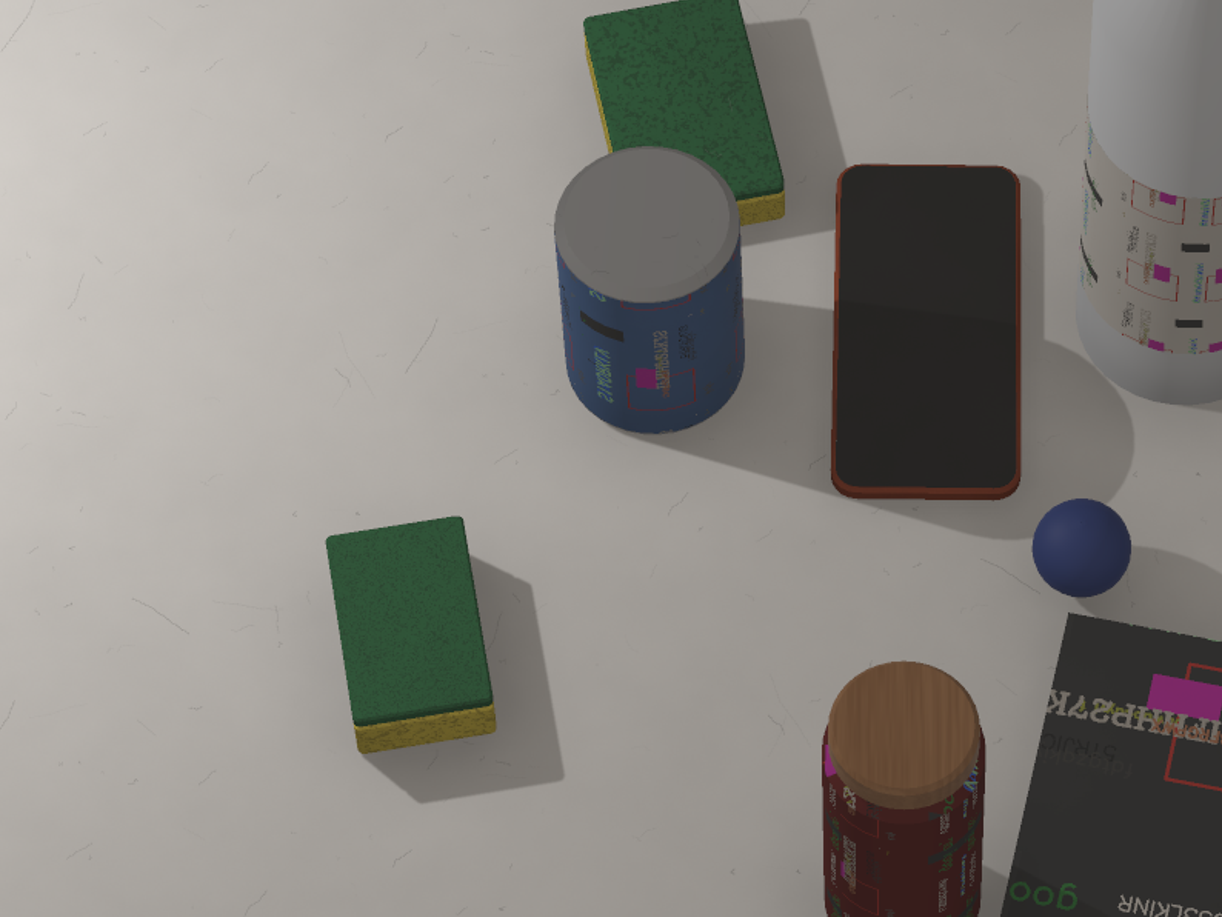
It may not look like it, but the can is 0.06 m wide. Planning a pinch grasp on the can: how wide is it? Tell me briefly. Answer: The width of the can is 0.06 m.
